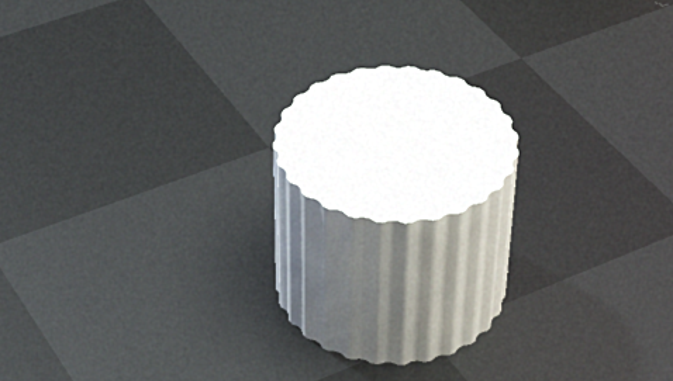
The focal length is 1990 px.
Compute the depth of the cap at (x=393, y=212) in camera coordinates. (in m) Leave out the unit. 0.264
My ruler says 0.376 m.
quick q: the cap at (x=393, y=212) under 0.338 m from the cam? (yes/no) No.
